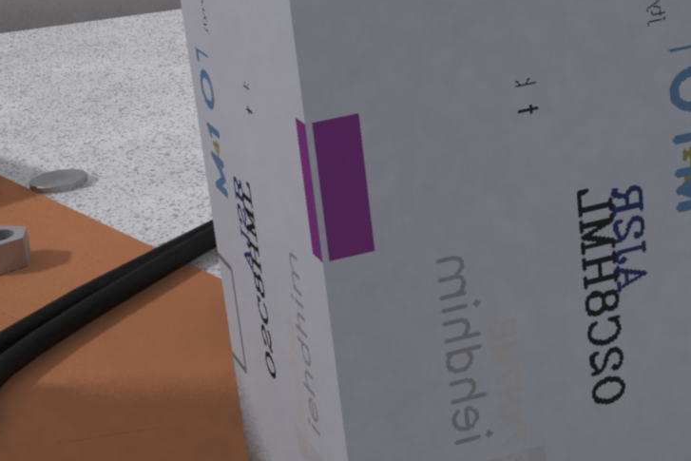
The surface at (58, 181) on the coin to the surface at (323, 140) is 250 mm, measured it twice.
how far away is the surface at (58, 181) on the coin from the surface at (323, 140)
250 mm.
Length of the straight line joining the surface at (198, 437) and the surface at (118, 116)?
227 mm.
